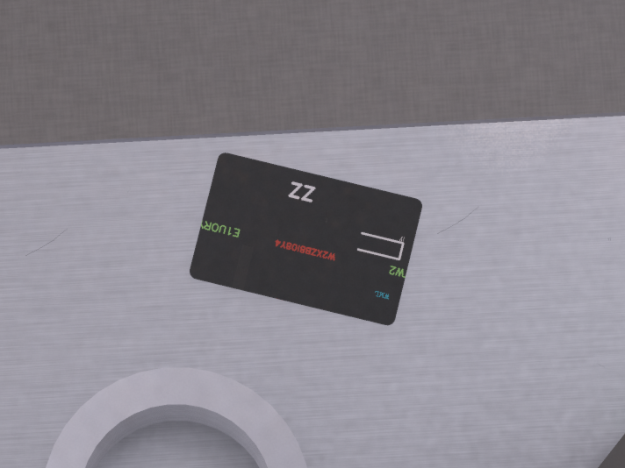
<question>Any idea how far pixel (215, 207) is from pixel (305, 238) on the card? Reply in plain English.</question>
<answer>roughly 0.04 m</answer>
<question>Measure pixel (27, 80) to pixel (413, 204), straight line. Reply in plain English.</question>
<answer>Roughly 0.96 m in a straight line.</answer>
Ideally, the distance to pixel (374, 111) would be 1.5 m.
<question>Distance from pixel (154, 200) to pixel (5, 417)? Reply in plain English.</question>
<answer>About 0.11 m, straight-line.</answer>
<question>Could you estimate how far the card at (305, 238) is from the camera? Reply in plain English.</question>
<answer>Roughly 1.55 m from the viewpoint.</answer>
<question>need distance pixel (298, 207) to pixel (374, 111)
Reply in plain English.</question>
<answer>Around 0.93 m, point to point.</answer>
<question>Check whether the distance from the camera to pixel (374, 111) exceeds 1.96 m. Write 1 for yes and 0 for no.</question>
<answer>1</answer>
